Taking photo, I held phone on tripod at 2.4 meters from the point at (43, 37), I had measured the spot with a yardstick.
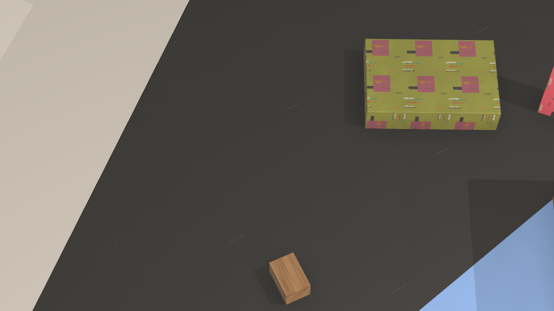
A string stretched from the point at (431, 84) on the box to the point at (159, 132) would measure 0.4 meters.
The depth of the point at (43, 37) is 2.4 meters.
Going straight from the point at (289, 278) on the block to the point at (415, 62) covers 0.4 meters.
